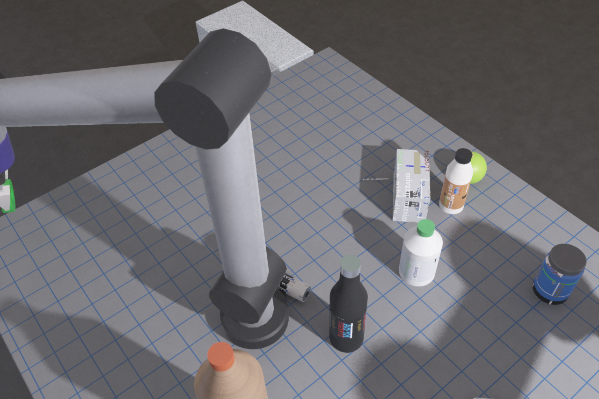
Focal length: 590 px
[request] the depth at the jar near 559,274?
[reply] approximately 98.7 centimeters
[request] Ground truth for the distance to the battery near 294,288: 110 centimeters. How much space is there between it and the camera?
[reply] 110 centimeters
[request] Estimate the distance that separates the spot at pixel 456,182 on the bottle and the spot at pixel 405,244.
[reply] approximately 19.2 centimeters
